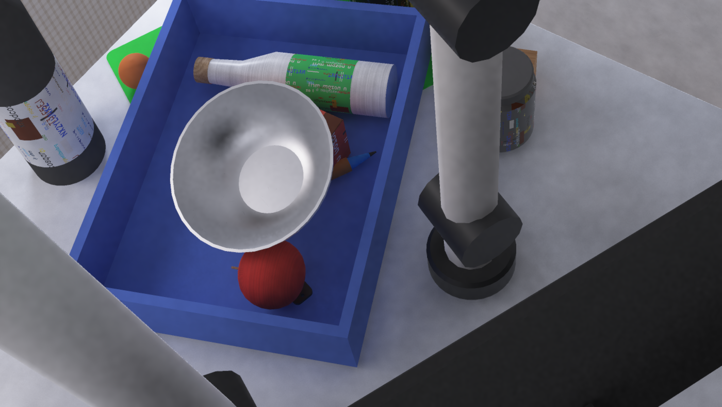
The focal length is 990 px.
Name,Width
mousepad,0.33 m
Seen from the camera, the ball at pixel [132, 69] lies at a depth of 1.158 m.
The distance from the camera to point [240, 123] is 1.032 m.
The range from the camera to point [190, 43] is 1.198 m.
